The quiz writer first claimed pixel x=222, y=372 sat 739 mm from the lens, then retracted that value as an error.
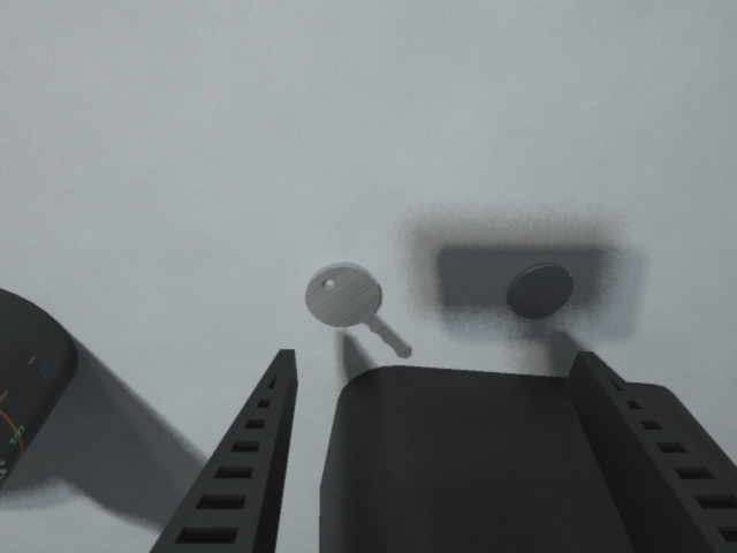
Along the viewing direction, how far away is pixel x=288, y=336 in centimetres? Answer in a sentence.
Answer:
It's 15.2 cm away.
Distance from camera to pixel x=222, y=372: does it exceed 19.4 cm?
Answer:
nope
